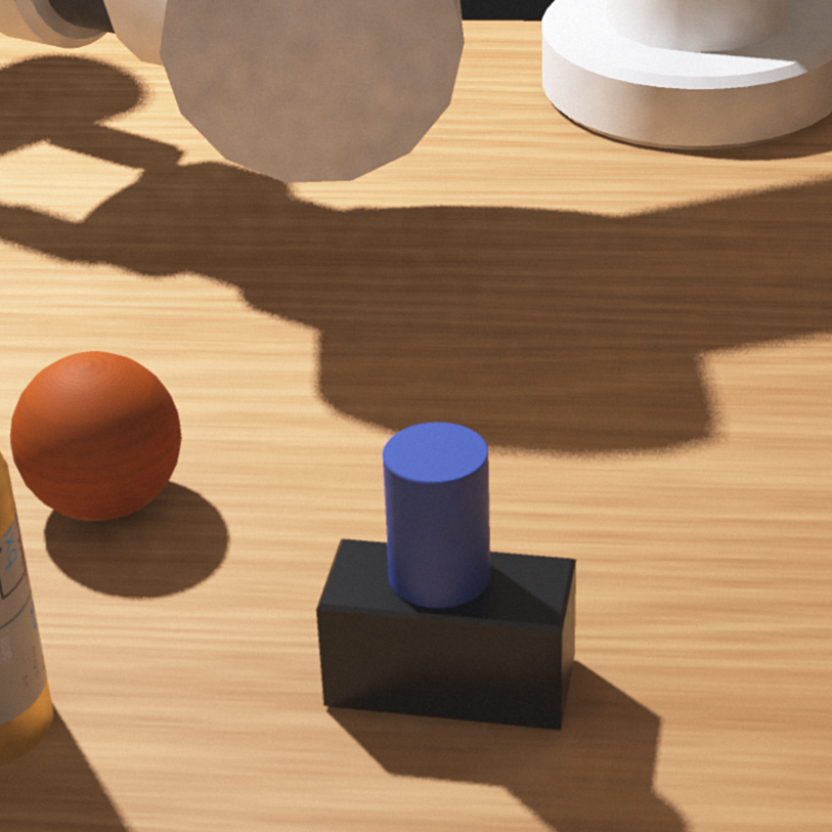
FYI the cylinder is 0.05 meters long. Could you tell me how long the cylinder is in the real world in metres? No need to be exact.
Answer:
0.05 meters.
